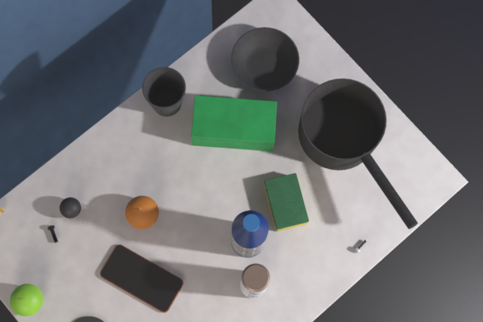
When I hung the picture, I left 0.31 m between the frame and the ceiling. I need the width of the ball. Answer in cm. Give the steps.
Depth ≈ 164.2 cm
Edge pixels: (59, 207), (80, 207)
Apparent size = 80 − 59 = 21 px
Focal length ≈ 830 px
True size = depth × apparent size / focal length = 164.2 × 21 / 830 = 4.2 cm
